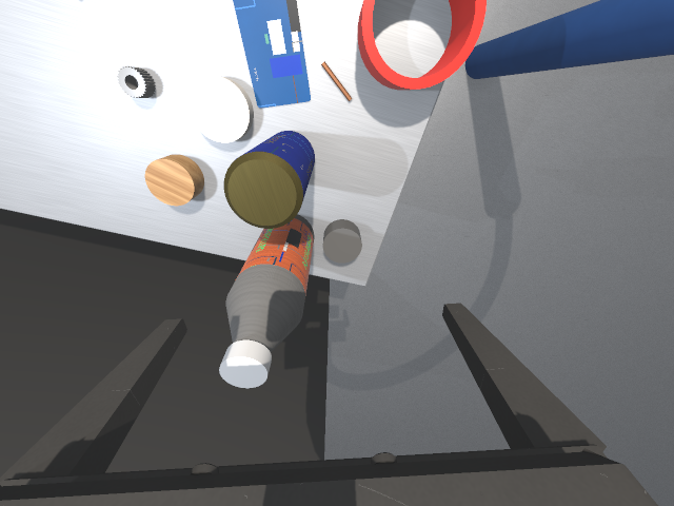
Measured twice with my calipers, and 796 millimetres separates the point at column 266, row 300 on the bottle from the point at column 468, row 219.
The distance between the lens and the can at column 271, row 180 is 133 millimetres.
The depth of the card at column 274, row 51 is 188 millimetres.
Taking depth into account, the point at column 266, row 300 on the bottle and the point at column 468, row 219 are 796 millimetres apart.
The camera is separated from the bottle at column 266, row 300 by 149 millimetres.
